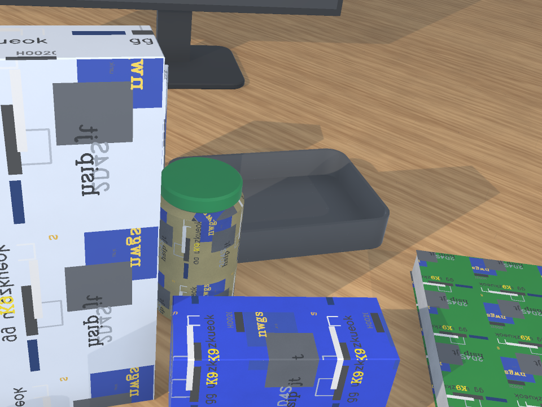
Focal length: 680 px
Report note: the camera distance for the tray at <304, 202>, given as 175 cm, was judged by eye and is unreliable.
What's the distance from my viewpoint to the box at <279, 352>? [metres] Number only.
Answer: 0.484
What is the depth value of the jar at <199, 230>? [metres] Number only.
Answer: 0.565
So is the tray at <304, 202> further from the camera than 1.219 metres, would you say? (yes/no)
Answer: No
